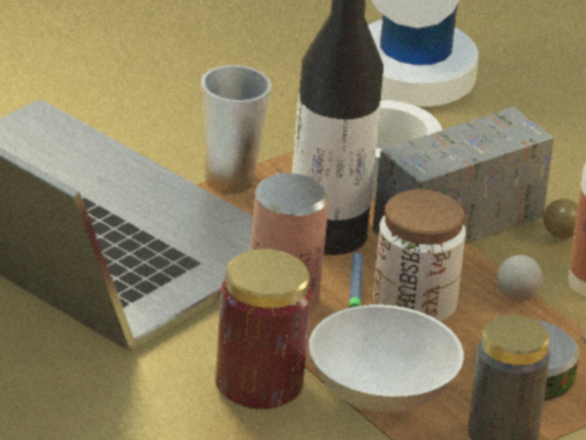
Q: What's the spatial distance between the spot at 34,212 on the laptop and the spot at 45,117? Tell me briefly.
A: Around 39 cm.
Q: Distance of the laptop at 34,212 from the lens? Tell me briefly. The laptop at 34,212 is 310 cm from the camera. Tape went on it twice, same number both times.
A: Depth: 310 cm.
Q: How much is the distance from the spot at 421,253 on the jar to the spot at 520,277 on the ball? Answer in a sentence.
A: I get 12 cm.
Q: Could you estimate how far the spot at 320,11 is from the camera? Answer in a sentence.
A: That's 371 cm.
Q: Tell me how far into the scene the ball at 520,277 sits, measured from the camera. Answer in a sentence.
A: The depth is 327 cm.
